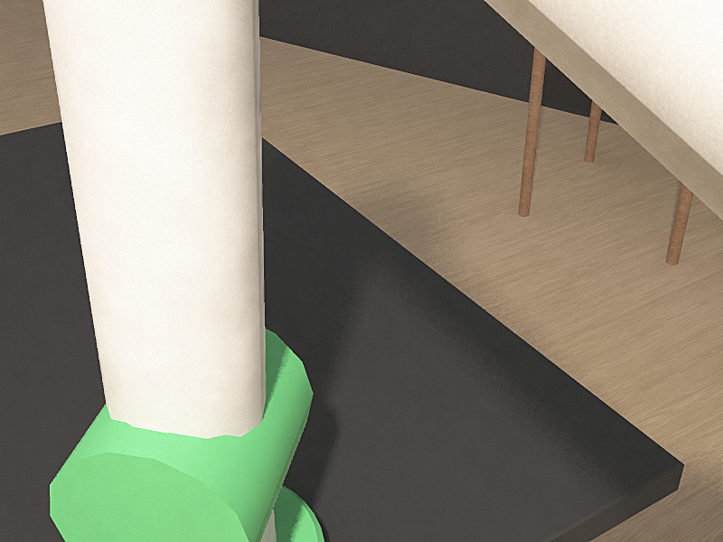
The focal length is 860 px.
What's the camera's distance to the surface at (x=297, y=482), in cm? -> 60 cm
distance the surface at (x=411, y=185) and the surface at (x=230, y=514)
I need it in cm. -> 195 cm
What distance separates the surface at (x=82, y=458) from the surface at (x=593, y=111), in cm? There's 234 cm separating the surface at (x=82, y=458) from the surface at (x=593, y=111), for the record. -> 234 cm
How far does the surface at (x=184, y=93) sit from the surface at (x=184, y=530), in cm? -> 23 cm
